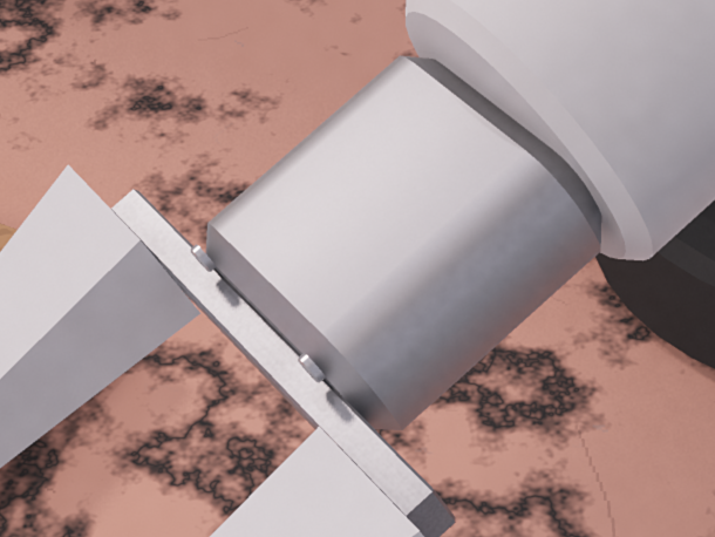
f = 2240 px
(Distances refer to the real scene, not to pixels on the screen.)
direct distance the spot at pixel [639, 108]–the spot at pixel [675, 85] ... 0.007 metres
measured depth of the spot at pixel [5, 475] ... 0.543 metres
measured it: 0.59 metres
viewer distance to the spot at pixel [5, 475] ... 0.59 metres
